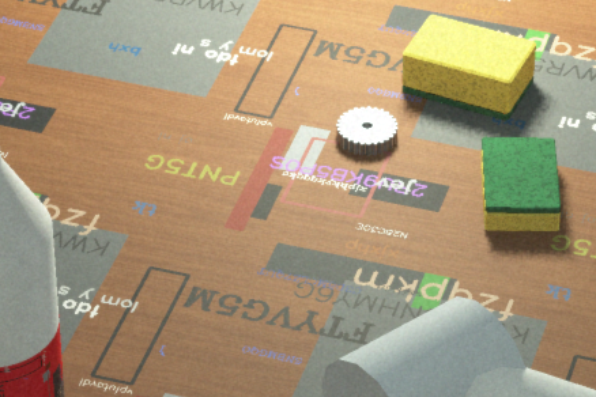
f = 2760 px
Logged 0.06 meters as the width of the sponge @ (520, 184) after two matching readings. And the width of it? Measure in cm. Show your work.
Real size ≈ 6.0 cm (your figure)
There's nothing to calculate: the width is 6.0 cm.
